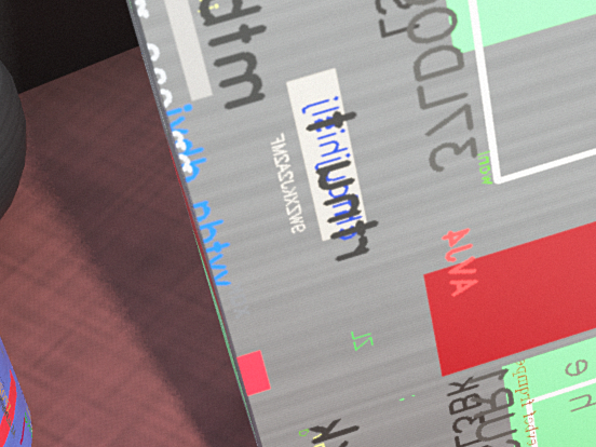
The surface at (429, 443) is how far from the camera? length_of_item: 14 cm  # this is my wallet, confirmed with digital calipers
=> 40.9 cm
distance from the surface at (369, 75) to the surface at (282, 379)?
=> 7.3 cm
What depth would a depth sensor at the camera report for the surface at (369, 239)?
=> 36.8 cm
